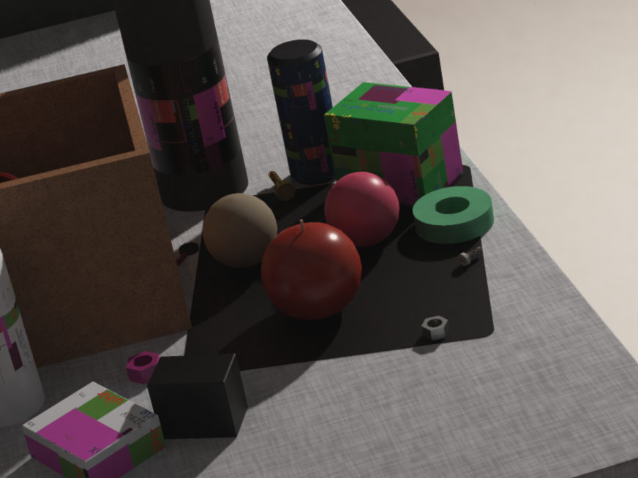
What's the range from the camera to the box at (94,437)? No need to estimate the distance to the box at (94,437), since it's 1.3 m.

That's 1.3 m.

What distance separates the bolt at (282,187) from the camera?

1.64 m.

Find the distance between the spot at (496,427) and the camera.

1.28 m from the camera.

